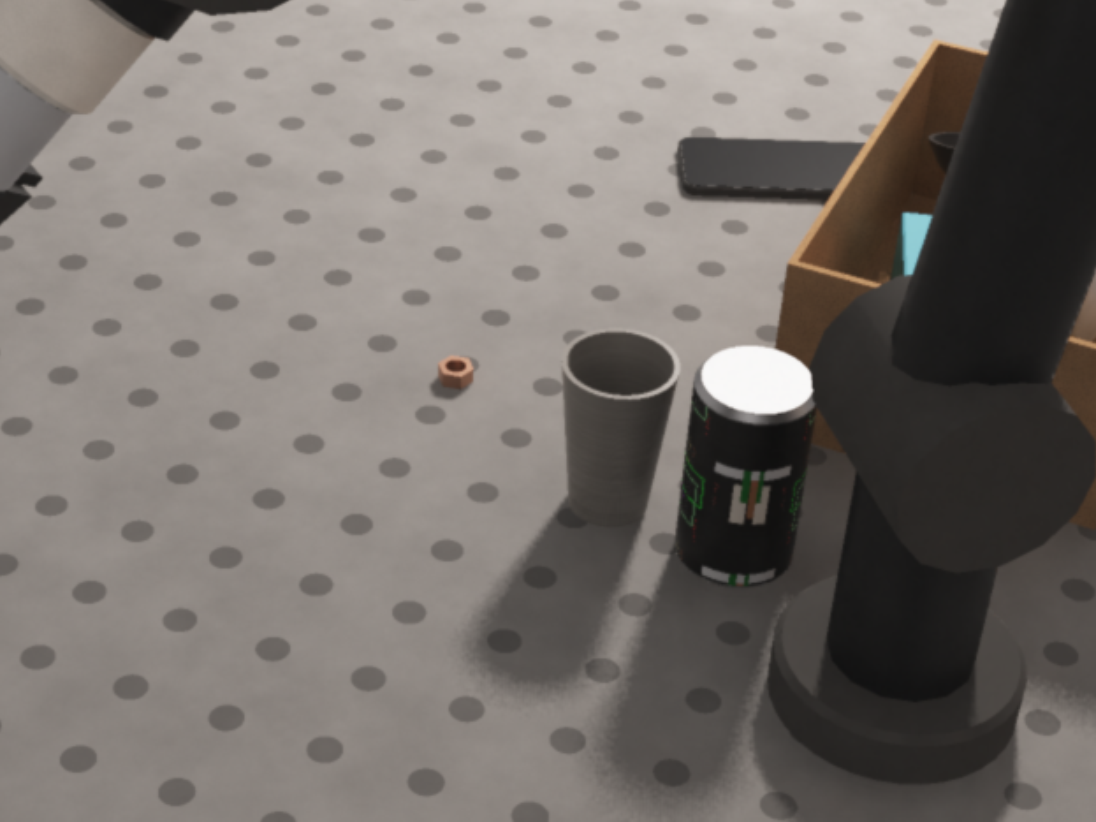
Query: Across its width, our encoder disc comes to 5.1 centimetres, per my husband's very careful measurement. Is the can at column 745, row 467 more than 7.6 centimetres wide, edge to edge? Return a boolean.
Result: false
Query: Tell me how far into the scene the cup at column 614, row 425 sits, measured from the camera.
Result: 121.8 centimetres
